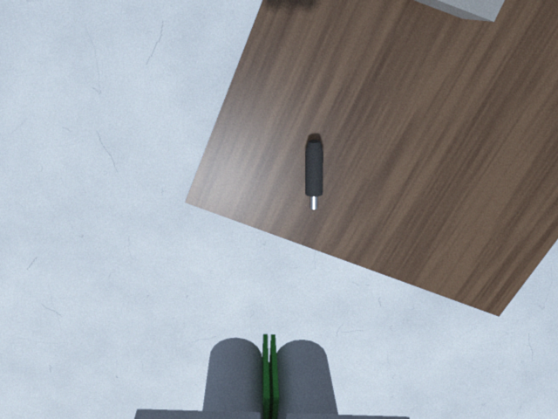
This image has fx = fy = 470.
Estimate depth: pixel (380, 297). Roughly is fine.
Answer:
Close to 36 cm.
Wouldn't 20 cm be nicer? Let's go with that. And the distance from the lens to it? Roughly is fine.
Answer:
Roughly 36 cm from the viewpoint.
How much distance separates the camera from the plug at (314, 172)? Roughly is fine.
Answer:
Maybe 30 cm.
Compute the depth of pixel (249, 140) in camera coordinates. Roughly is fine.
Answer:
Maybe 30 cm.
